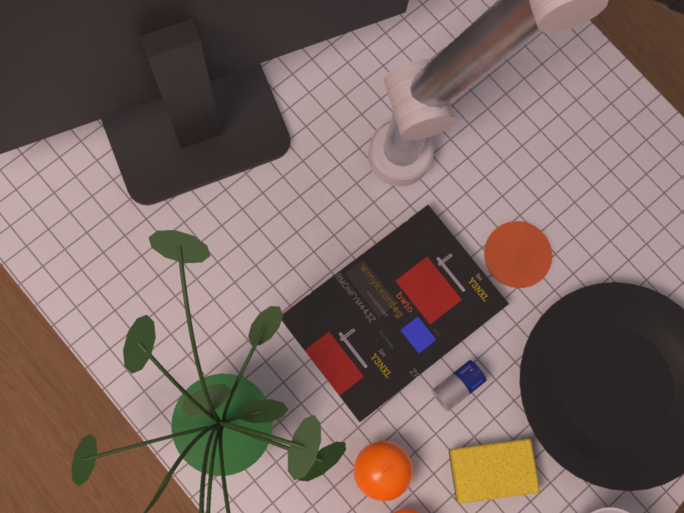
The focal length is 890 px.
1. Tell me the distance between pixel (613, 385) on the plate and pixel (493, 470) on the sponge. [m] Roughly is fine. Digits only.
0.19
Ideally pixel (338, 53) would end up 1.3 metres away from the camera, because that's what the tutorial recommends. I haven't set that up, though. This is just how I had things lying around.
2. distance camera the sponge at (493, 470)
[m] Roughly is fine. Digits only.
1.06
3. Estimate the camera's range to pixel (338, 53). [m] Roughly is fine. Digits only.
1.19
